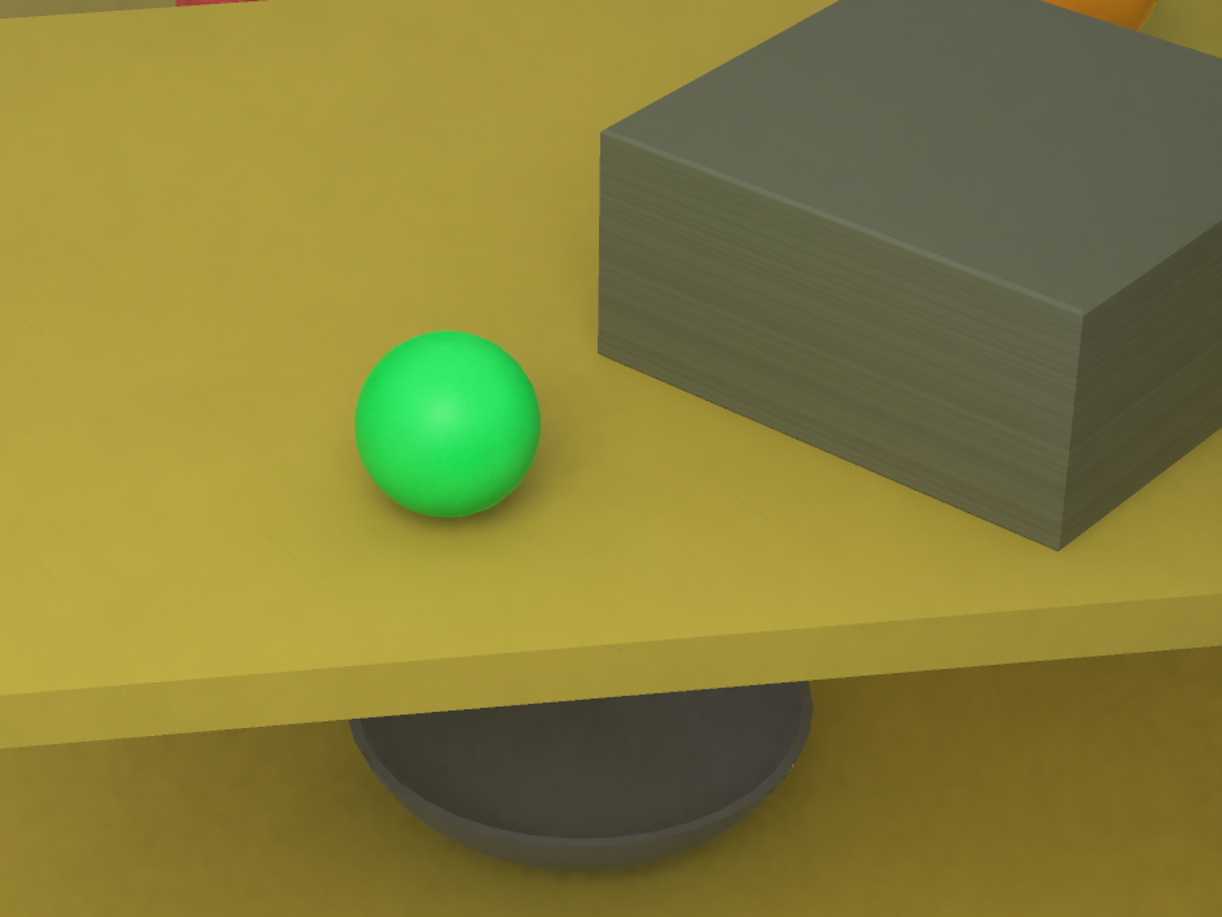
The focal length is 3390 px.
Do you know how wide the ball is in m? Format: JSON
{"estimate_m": 0.039}
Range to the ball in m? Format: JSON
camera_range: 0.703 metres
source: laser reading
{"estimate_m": 0.703}
